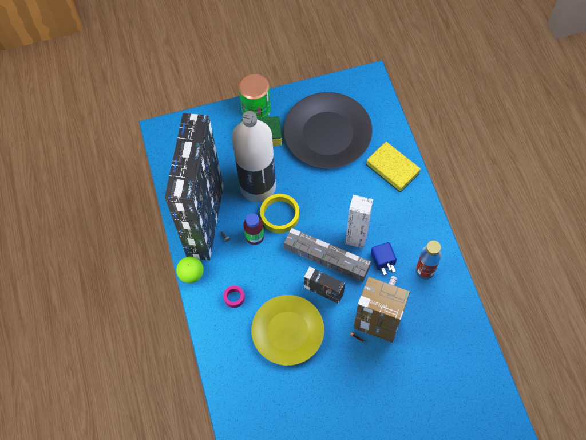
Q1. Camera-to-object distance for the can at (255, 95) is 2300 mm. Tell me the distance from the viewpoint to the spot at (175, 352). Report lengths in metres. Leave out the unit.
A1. 2.97

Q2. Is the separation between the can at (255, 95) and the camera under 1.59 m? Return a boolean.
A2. false

